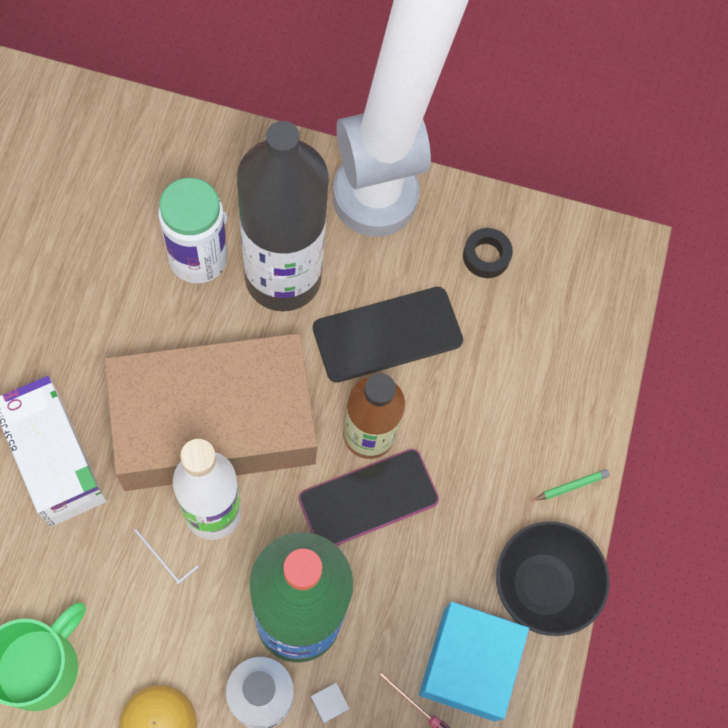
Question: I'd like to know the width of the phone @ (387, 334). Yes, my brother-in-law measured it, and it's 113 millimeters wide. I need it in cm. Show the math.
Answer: Real size = 11.3 cm (given)
No estimate is needed, so the answer is 11.3 cm.
